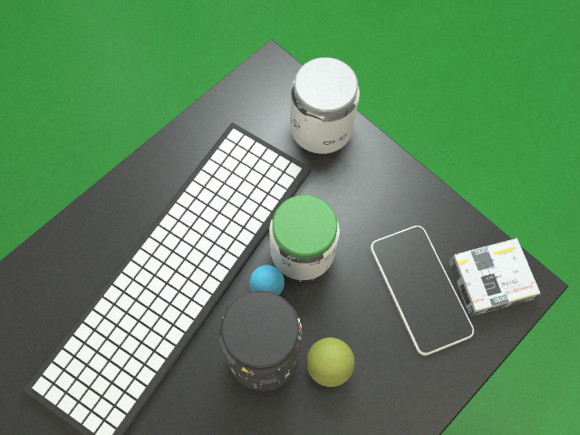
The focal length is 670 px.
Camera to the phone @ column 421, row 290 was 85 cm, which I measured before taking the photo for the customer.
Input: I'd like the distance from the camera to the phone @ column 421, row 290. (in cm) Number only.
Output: 85
